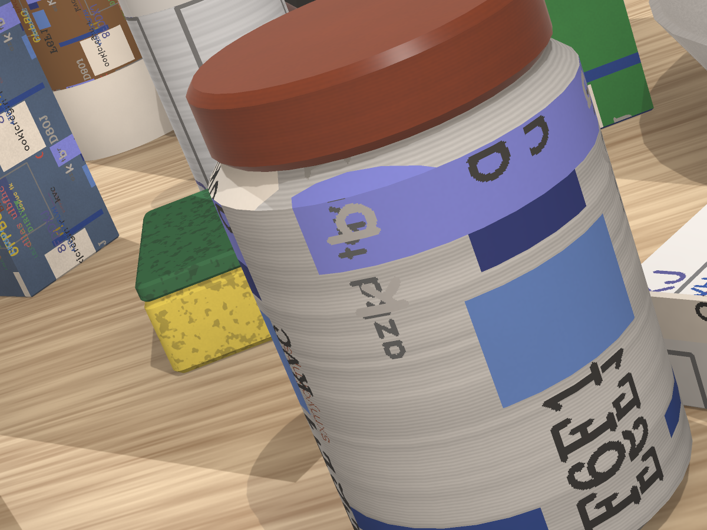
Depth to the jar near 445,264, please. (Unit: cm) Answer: Approximately 22.1 centimeters.
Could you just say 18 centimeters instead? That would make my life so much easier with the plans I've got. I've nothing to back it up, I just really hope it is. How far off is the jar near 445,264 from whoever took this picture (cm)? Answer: Approximately 22.1 centimeters.
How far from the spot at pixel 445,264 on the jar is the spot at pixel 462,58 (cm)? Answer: Approximately 3.4 centimeters.
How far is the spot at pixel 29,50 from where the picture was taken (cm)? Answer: Approximately 51.8 centimeters.
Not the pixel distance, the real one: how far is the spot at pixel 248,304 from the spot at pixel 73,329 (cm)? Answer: Approximately 10.3 centimeters.
